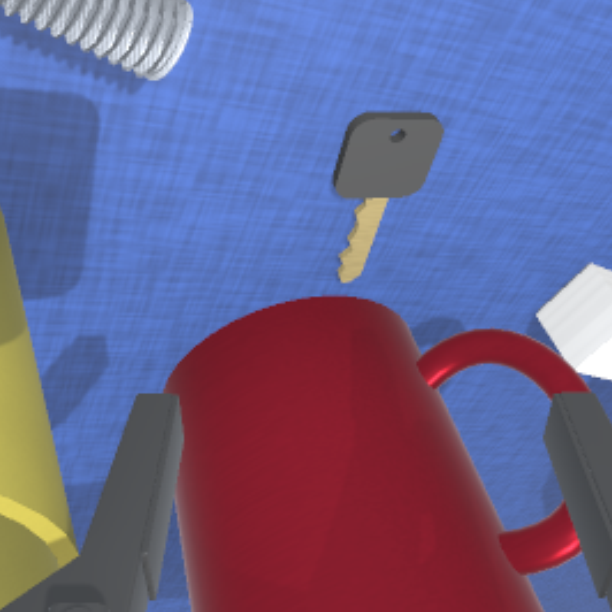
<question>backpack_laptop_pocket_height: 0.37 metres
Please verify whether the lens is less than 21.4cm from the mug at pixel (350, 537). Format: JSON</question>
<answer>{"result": true}</answer>
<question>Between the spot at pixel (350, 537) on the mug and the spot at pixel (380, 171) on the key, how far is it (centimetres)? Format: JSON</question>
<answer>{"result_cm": 8.3}</answer>
